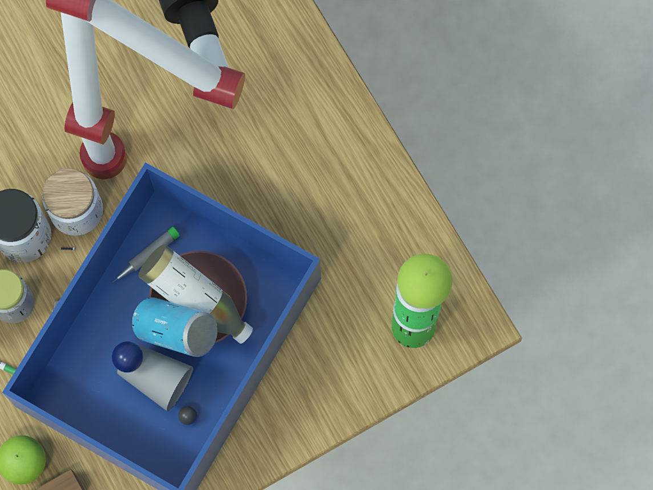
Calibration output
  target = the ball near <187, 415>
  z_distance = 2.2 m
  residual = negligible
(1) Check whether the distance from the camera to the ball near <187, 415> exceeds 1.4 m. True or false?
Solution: true
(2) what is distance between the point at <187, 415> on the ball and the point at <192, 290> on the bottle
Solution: 0.15 m
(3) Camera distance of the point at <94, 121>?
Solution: 2.15 m
